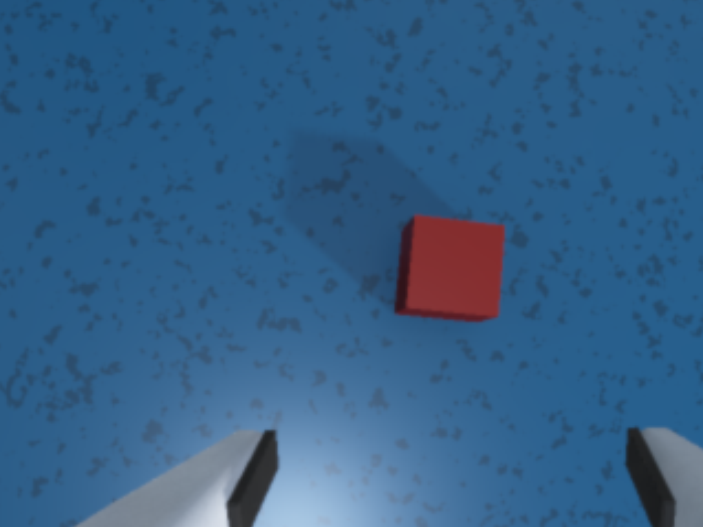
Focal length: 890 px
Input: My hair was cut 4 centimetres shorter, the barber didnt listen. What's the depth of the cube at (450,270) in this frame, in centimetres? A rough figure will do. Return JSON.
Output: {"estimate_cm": 26}
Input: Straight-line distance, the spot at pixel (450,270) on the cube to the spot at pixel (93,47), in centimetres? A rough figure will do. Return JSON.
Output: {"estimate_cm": 14}
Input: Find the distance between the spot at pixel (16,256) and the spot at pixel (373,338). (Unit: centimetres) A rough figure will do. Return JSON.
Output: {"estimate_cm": 12}
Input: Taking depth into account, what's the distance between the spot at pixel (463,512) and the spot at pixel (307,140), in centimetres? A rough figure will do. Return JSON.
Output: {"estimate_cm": 13}
